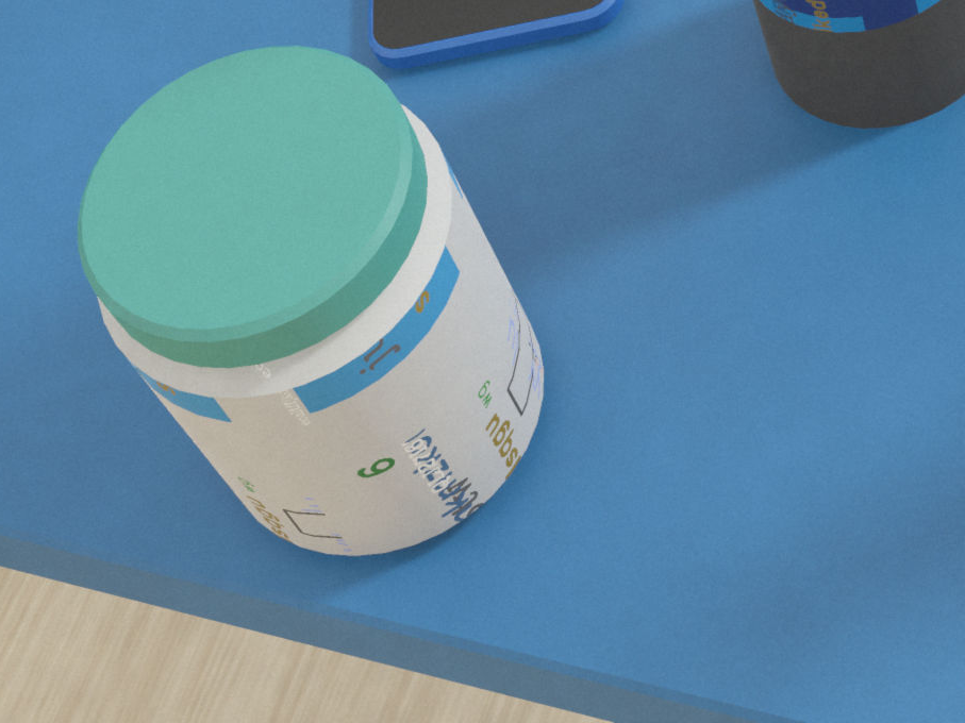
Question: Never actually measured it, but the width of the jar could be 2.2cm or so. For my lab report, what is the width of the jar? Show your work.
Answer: Distance from the camera ≈ 51.8 cm
Edges: (173, 415), (460, 186)
Size in pixels = √((460 - 173)² + (415 - 186)²) = 367 px
Focal length ≈ 2290 px
True size = distance from the camera × size in pixels / focal length = 51.8 × 367 / 2290 = 8.3 cm
